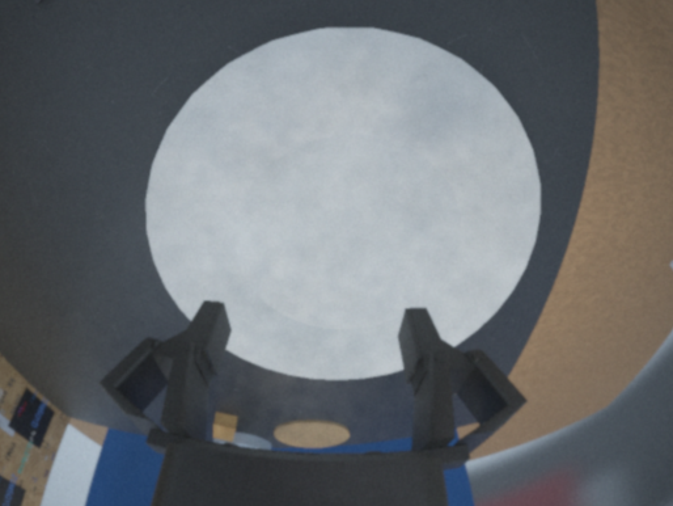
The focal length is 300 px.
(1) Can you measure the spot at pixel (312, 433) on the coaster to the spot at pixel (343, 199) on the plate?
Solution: Around 32.1 centimetres, point to point.
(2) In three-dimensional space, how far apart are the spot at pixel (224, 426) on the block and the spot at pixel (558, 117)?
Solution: Roughly 43.3 centimetres in a straight line.
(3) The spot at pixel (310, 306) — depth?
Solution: Its depth is about 20.4 centimetres.
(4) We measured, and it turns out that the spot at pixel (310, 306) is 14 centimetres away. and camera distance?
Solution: That's 14 centimetres.
